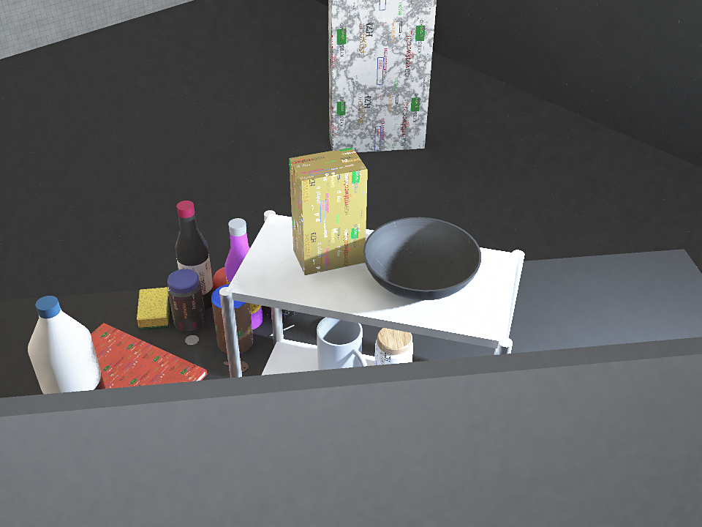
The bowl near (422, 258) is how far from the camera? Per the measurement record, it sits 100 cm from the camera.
100 cm.
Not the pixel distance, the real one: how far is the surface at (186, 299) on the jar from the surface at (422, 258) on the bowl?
40.5 cm.
